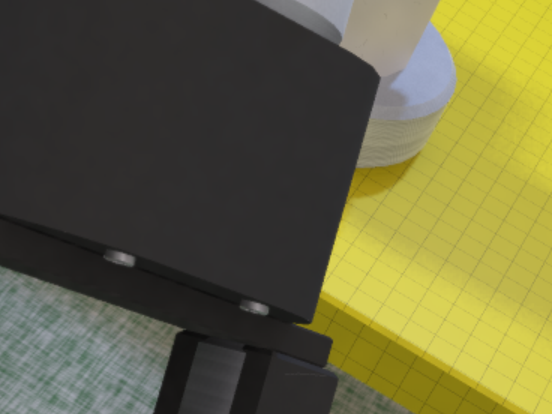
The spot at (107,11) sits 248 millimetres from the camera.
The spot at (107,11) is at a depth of 248 millimetres.
